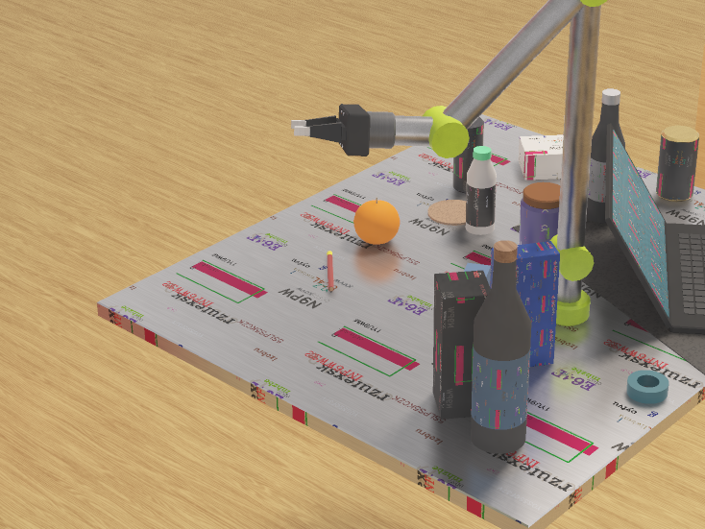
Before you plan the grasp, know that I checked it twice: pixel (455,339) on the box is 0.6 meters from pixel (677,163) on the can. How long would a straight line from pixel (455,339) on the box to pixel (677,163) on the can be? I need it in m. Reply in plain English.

Straight line: 0.6 meters.

